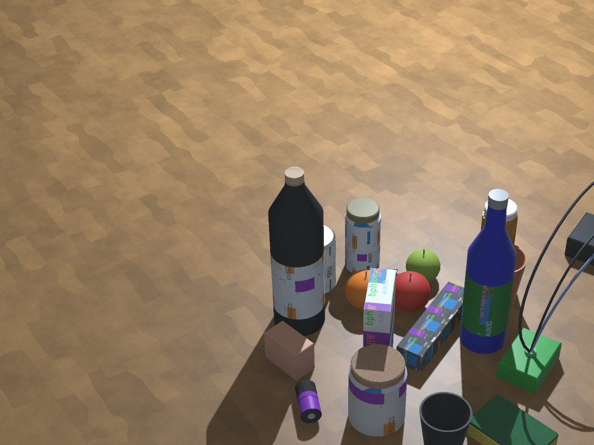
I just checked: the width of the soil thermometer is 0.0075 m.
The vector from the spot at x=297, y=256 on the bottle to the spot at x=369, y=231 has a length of 0.2 m.
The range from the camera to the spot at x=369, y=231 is 1.8 m.
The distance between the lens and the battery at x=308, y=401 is 1.6 m.
